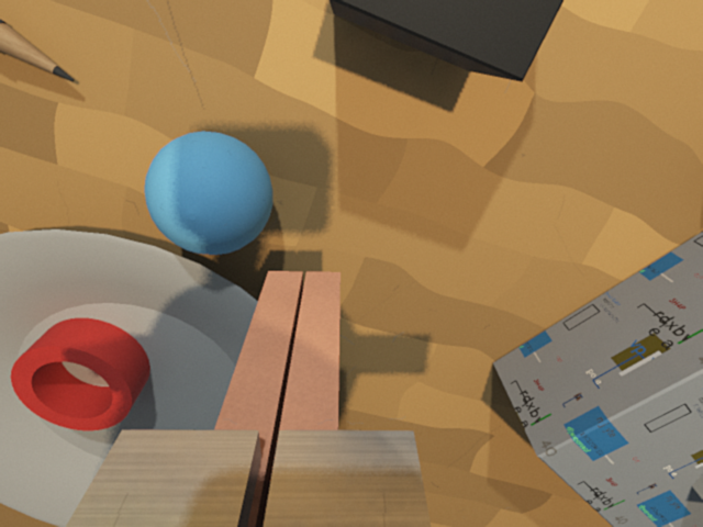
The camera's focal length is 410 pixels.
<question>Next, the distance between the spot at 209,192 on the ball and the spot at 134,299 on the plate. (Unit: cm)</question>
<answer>8.1 centimetres</answer>
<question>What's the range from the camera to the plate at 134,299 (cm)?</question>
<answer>17.1 centimetres</answer>
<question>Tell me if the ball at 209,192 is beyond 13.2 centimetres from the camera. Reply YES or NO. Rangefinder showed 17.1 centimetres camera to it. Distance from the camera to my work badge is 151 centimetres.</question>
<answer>YES</answer>
